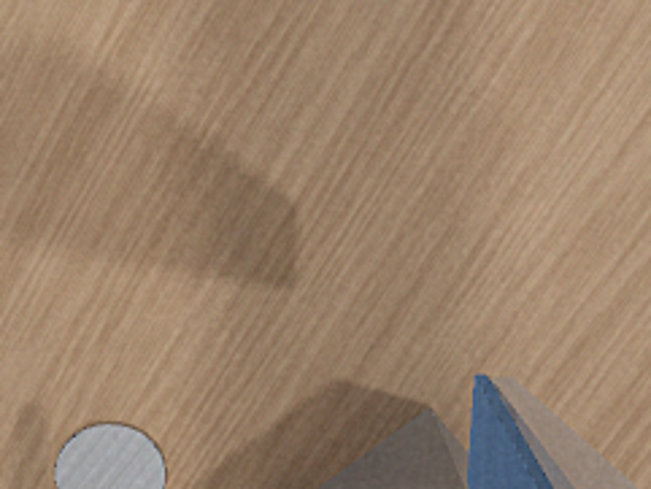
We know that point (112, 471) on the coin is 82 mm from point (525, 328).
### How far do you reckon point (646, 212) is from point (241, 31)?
80 mm

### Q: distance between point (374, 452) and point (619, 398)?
49 mm

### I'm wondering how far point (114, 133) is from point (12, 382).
50 mm

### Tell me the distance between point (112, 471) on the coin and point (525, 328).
82 mm

